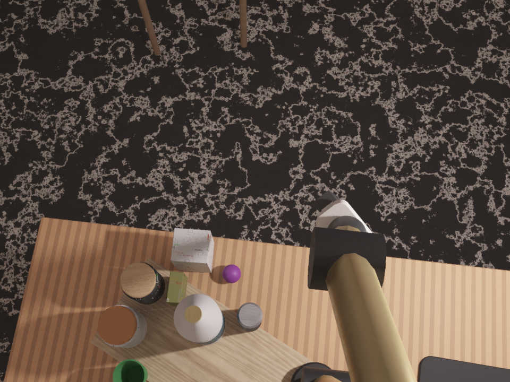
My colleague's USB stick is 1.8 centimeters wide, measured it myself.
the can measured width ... 5.1 centimeters
